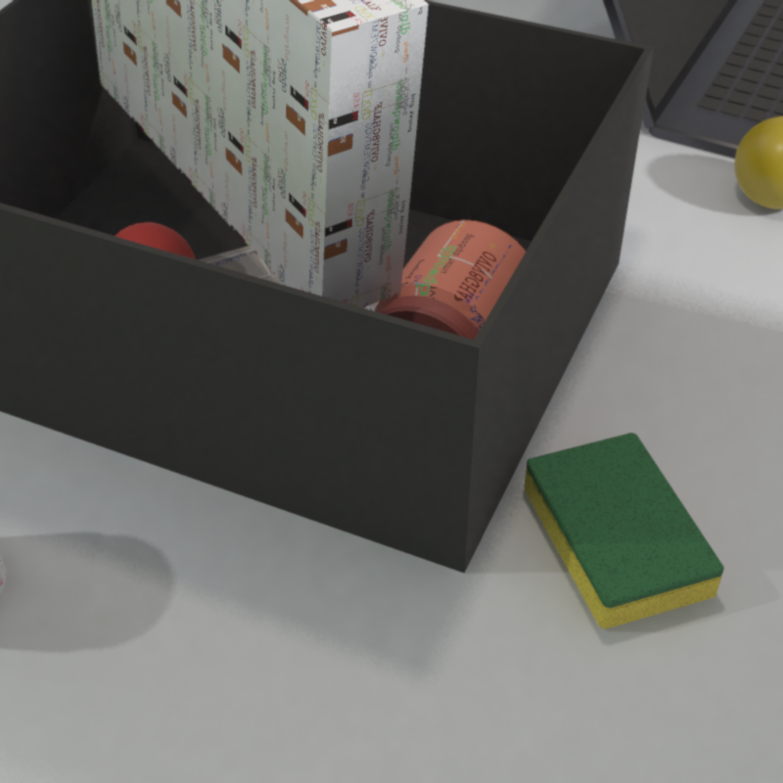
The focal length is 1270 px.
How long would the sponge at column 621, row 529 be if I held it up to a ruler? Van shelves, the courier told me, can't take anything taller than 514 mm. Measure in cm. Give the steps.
Depth ~ 71.0 cm
Edges: (578, 446), (668, 610)
Apparent size = sqrt((668 - 578)**2 + (610 - 446)**2) = 187 px
Physical size = depth * apparent size / focal length = 71.0 * 187 / 1270 = 10.5 cm
